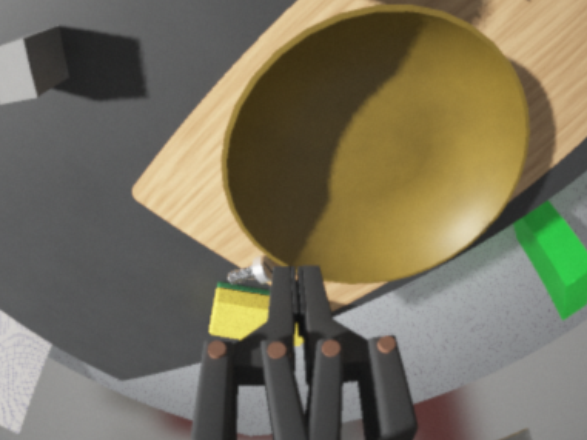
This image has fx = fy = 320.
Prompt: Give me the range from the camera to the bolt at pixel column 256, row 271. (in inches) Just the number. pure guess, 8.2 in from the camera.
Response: 9.9

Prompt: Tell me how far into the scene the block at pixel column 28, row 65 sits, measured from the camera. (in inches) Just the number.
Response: 4.6

